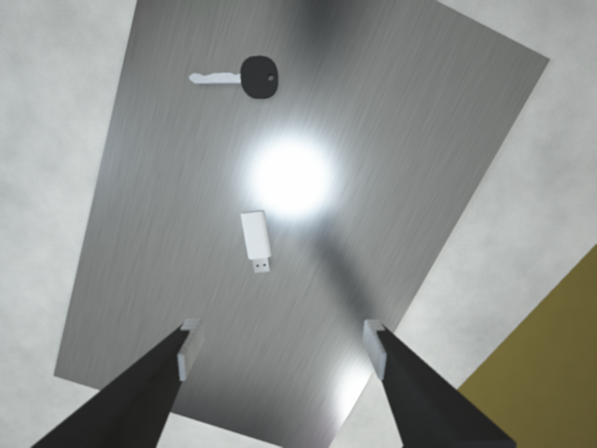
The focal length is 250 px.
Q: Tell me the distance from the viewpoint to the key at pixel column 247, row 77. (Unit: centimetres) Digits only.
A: 16.1
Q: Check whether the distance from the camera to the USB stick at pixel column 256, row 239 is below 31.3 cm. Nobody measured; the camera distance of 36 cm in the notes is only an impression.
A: yes
